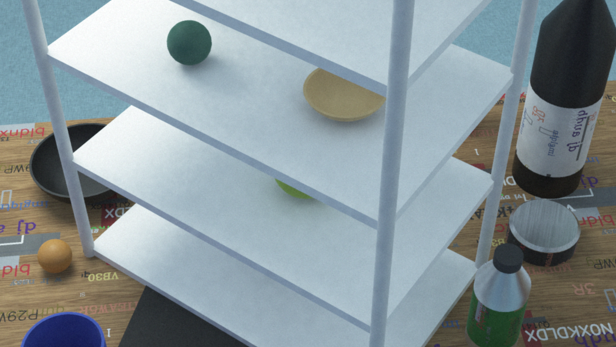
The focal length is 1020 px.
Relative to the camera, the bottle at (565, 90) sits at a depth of 117 centimeters.
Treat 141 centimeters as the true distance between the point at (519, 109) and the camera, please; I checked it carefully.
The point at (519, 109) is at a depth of 141 centimeters.
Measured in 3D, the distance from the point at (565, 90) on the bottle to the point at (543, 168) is 13 centimeters.
